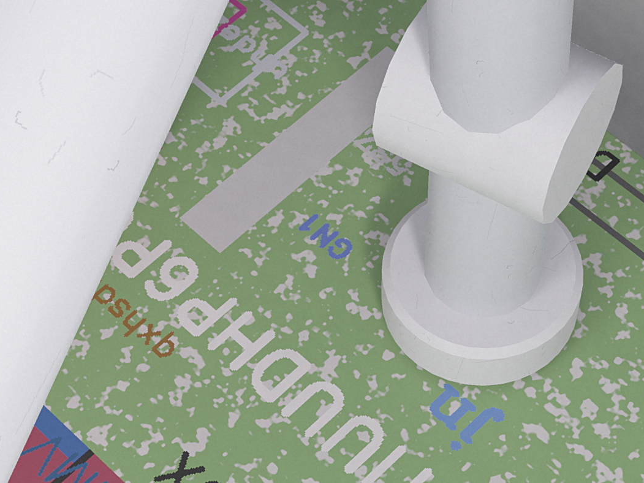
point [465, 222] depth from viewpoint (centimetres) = 87.1
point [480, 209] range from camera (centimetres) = 85.9
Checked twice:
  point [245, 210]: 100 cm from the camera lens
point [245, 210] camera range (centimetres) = 100
